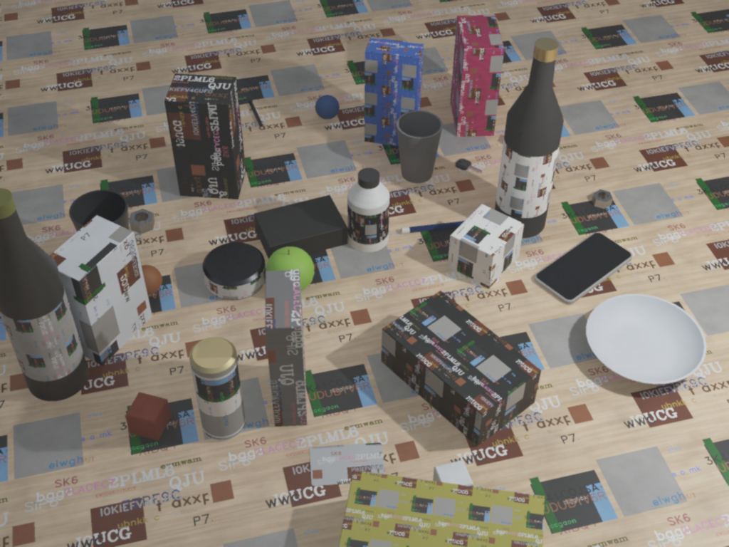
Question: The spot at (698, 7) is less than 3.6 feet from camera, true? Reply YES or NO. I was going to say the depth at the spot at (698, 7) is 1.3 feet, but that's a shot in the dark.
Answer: NO

